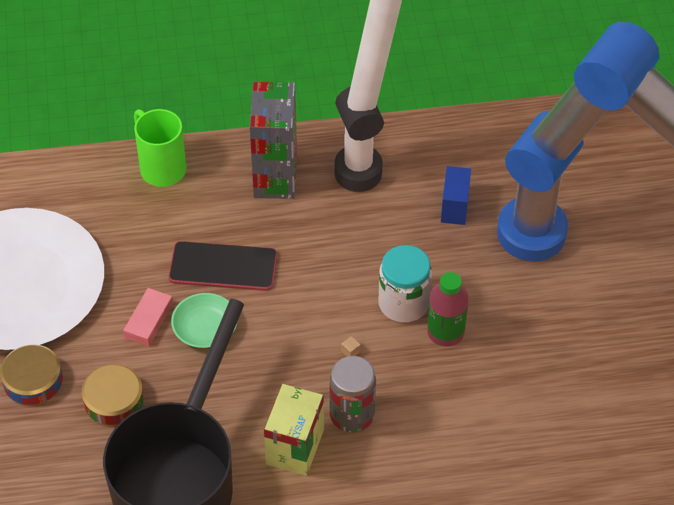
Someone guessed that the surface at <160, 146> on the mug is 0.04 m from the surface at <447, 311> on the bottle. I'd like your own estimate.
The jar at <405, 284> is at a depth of 2.44 m.
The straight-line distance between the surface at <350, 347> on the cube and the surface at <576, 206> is 0.44 m.
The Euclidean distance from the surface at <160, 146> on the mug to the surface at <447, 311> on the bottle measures 0.52 m.
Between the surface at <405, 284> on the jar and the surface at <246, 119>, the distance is 1.2 m.
